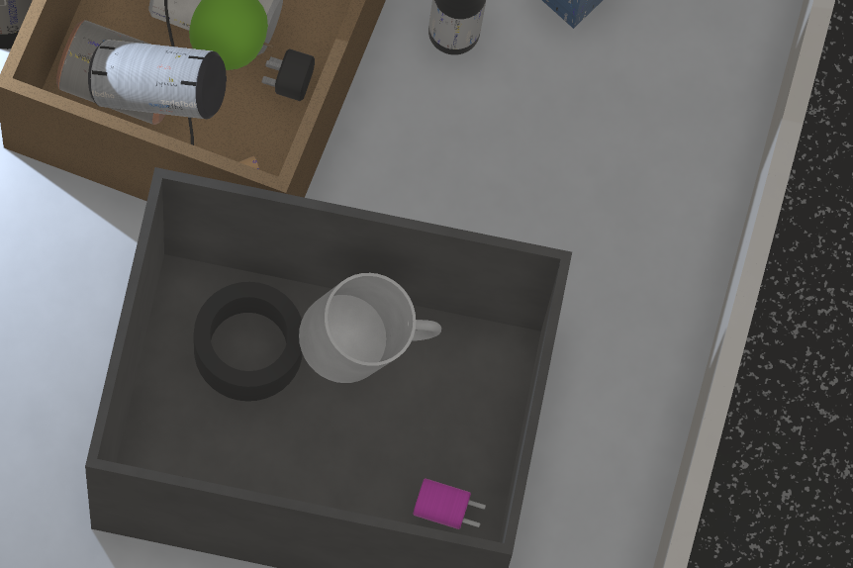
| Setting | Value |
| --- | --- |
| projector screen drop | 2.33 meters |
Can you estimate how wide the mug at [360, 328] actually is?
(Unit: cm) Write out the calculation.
Depth ~ 374.9 cm
Opposite edges: (305, 358), (408, 296)
Size in pixels = sqrt((408 - 305)**2 + (358 - 296)**2) = 120 px
Focal length ~ 3890 px
True size = depth * size in pixels / focal length = 374.9 * 120 / 3890 = 11.6 cm
